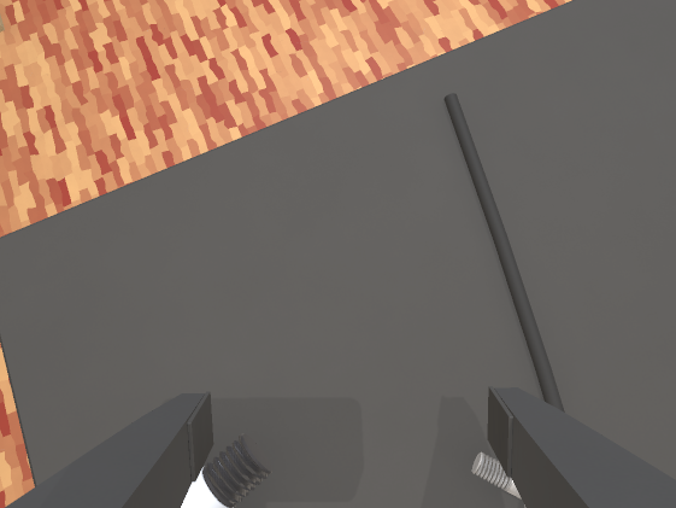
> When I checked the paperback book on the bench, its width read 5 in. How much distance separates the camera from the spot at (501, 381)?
Approximately 7 in
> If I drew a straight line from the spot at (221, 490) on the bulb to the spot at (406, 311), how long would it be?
Approximately 4 in
